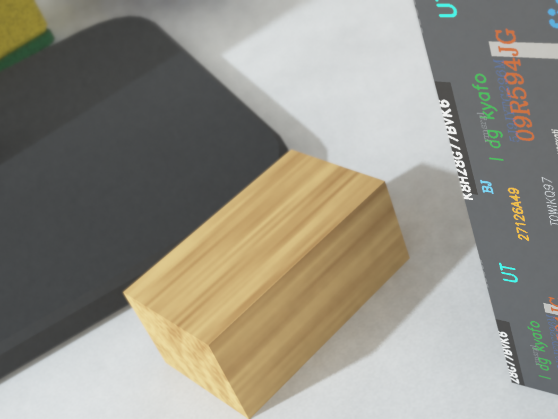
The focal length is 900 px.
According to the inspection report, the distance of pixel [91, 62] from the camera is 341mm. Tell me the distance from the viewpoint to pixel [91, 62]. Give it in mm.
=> 341mm
